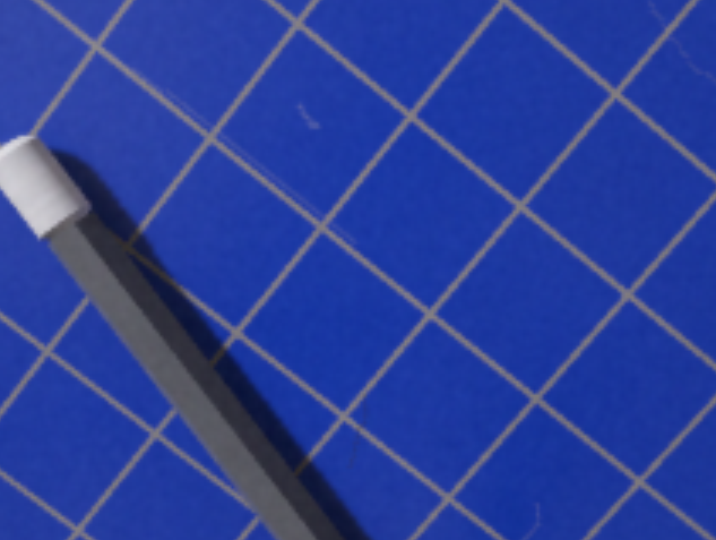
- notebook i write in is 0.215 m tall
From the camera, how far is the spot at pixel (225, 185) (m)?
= 0.121
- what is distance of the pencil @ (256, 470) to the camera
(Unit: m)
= 0.12
